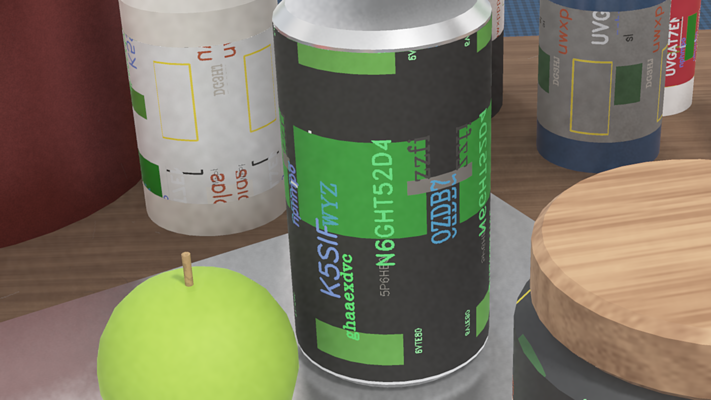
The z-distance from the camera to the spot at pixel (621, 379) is 22.6 centimeters.
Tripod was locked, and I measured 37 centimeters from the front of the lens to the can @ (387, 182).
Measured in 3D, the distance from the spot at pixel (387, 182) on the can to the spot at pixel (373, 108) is 2.4 centimeters.
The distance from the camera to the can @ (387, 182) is 37 centimeters.
